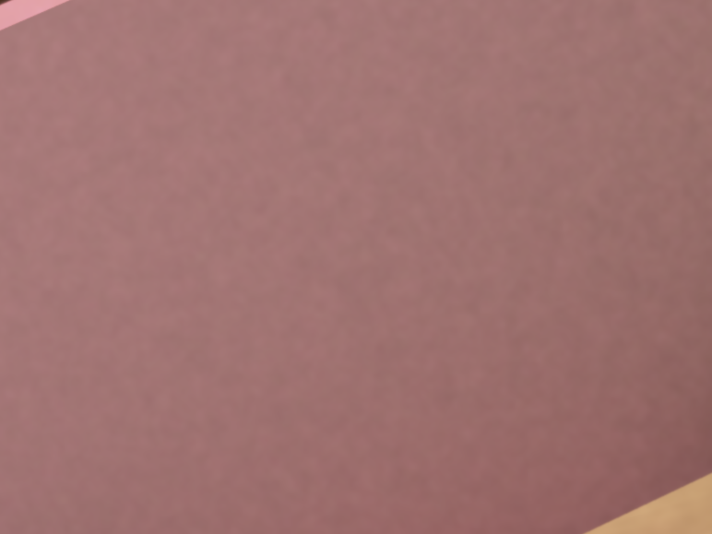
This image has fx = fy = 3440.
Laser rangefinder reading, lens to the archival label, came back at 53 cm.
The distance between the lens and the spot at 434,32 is 56 cm.
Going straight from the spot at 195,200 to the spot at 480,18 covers 6 cm.
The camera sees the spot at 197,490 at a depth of 60 cm.
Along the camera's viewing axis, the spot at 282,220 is 57 cm out.
